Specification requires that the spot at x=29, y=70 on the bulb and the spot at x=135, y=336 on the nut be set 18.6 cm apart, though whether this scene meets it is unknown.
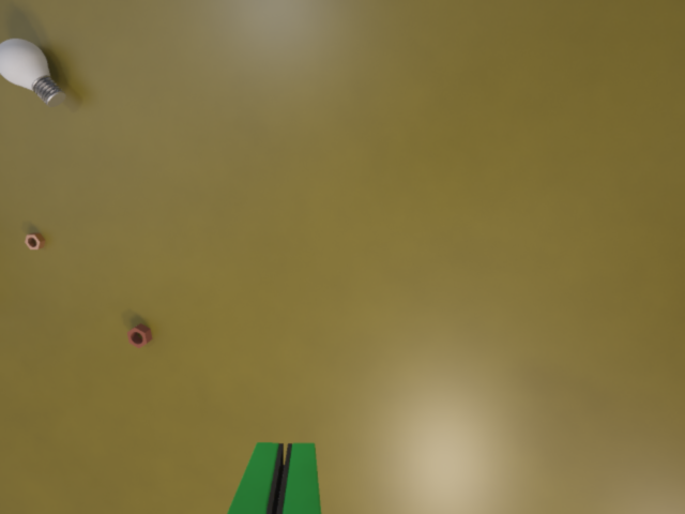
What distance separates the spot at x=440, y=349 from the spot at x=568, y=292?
about 7.6 cm
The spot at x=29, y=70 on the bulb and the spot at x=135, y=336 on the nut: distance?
about 16.5 cm
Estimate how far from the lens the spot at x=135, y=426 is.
about 34.3 cm
